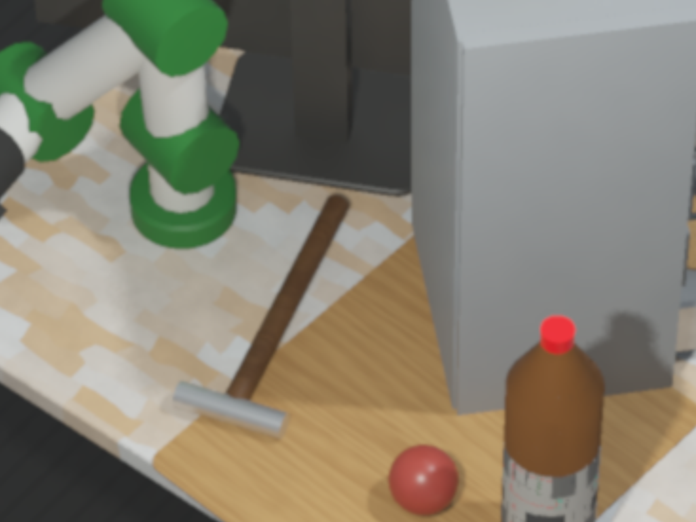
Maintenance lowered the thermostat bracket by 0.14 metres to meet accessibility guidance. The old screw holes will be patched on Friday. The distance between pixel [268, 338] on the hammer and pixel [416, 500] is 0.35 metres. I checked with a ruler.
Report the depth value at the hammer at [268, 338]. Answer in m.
5.01 metres.
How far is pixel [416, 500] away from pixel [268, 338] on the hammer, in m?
0.35 metres.
